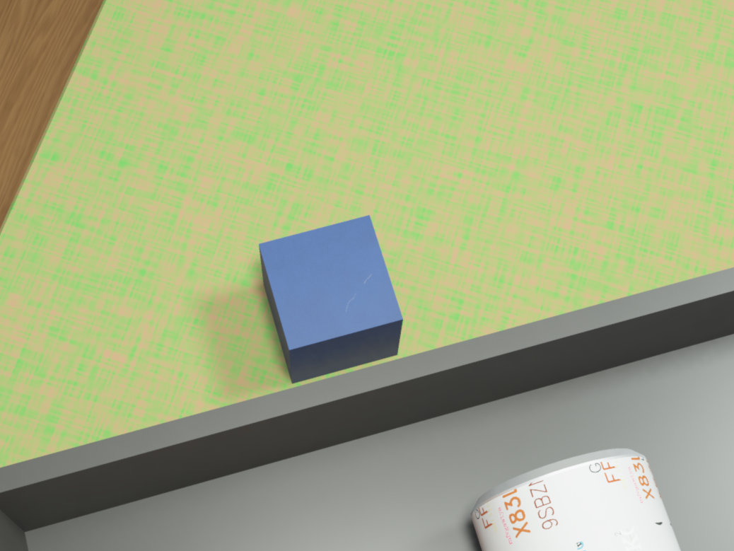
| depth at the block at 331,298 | 579 millimetres |
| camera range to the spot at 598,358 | 597 millimetres |
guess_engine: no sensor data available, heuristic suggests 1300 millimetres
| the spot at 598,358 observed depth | 597 millimetres |
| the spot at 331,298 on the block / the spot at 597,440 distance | 134 millimetres |
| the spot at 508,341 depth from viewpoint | 547 millimetres |
